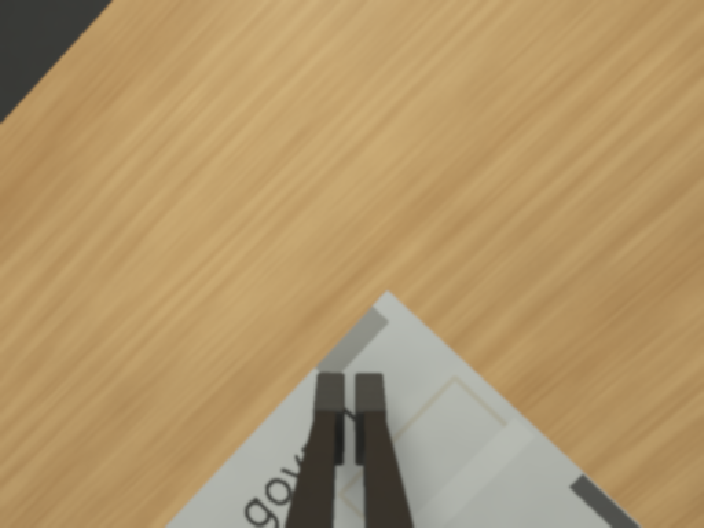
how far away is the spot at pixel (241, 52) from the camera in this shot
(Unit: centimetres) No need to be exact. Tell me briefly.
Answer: Roughly 14 centimetres from the viewpoint.
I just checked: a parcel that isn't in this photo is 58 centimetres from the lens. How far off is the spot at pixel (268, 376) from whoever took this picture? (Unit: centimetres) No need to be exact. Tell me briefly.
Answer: Close to 14 centimetres.
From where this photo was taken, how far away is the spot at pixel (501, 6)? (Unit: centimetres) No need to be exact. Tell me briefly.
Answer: Looks like 13 centimetres.
